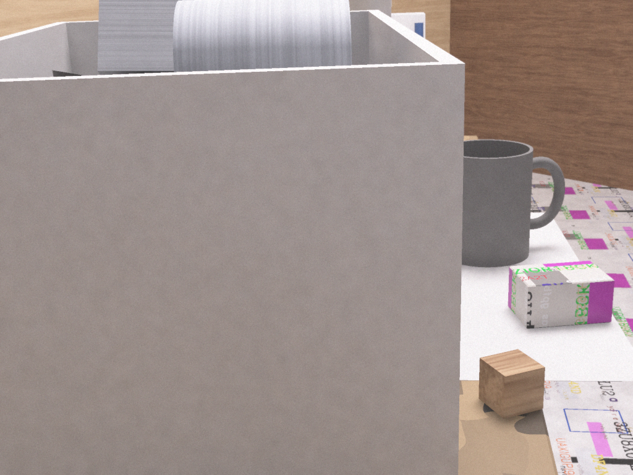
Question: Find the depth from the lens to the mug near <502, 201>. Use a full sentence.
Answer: The camera sees the mug near <502, 201> at a depth of 73.5 centimeters.

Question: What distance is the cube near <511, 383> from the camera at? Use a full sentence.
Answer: The depth at the cube near <511, 383> is 50.3 centimeters.

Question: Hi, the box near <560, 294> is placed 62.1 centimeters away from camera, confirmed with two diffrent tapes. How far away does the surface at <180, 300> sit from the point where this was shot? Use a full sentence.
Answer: Measured from the camera, the surface at <180, 300> is 36.8 centimeters away.

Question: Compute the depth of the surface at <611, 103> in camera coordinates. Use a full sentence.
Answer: The camera is separated from the surface at <611, 103> by 377.7 centimeters.

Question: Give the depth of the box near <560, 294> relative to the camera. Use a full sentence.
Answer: The box near <560, 294> has a depth from the camera of 62.1 centimeters.

